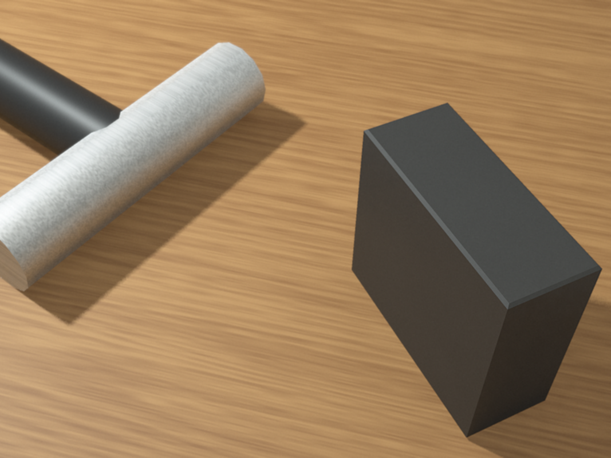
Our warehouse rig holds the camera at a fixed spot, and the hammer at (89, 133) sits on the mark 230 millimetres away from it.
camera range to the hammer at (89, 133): 230 millimetres
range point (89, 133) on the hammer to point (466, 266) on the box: 115 millimetres
